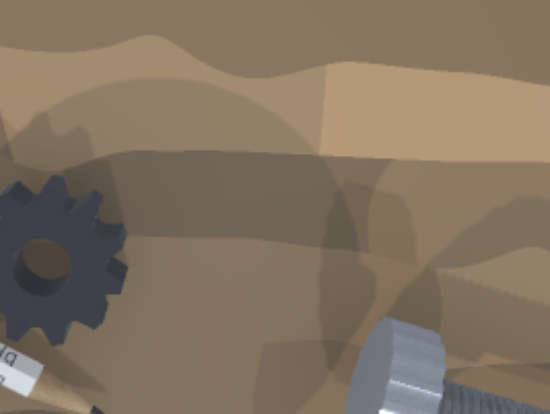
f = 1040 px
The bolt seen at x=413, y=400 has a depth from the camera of 0.194 m.
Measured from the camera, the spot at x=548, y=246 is 0.217 m away.
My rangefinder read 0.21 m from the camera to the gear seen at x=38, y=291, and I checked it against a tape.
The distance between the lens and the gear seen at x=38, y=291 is 0.21 m.
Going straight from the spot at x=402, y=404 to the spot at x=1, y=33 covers 0.107 m.
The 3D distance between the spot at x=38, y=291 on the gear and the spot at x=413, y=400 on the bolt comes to 0.077 m.
